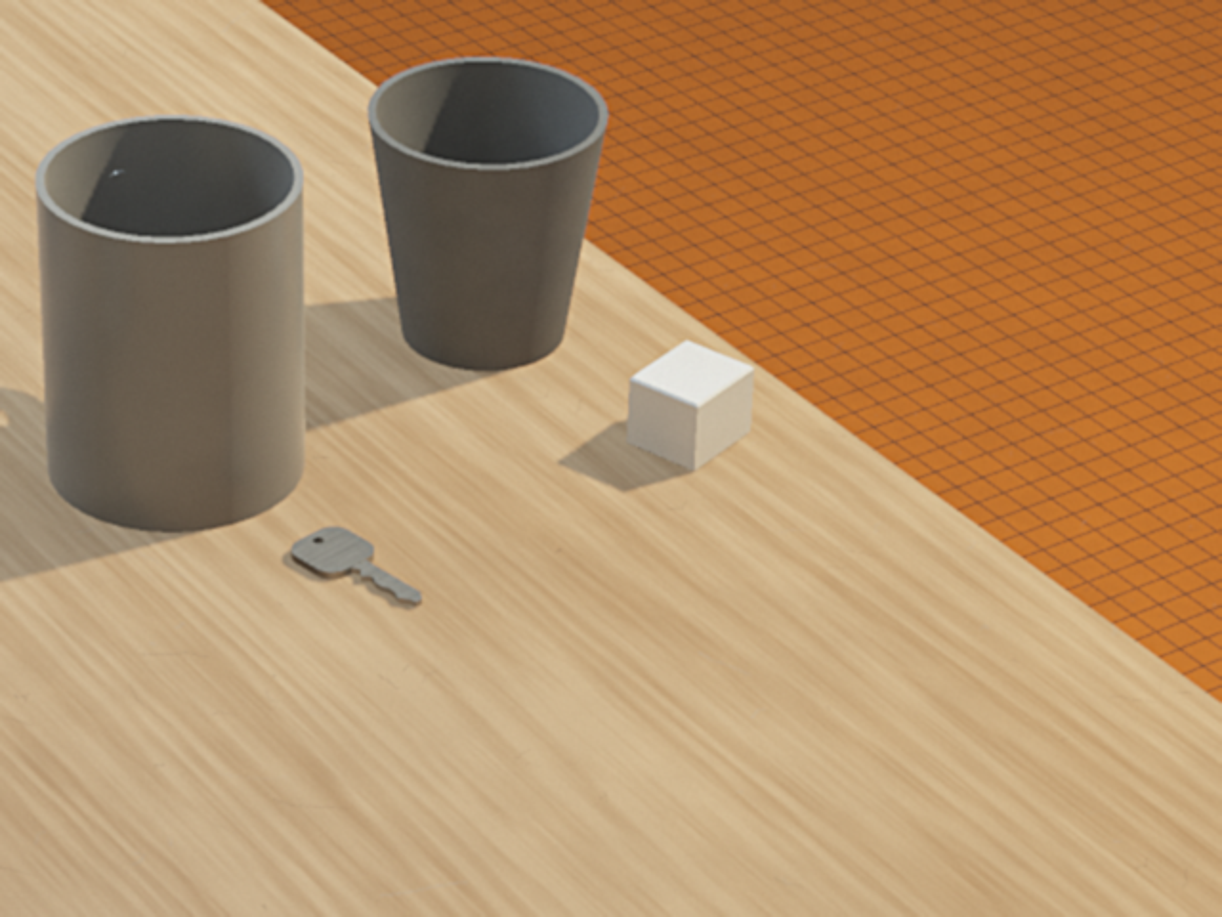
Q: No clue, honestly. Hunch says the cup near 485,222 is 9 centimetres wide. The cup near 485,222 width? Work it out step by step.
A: Depth ~ 155.6 cm
Opposite edges: (381, 192), (583, 233)
Size in pixels = sqrt((583 - 381)**2 + (233 - 192)**2) = 206 px
Focal length ~ 4310 px
Real size = depth * size in pixels / focal length = 155.6 * 206 / 4310 = 7.4 cm
